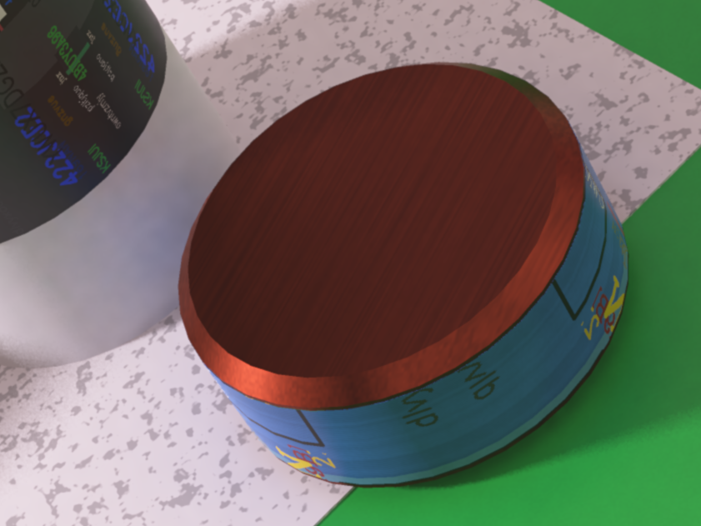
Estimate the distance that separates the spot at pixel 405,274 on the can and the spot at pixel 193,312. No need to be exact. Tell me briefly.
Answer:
approx 2 inches
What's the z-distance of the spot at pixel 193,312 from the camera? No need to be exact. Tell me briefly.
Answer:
About 22 inches from the camera.
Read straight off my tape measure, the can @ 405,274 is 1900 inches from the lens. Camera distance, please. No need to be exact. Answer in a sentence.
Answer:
About 21 inches, going by the photo. Is 1900 inches a typo?
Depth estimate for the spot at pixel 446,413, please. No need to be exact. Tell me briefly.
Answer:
Roughly 21 inches.
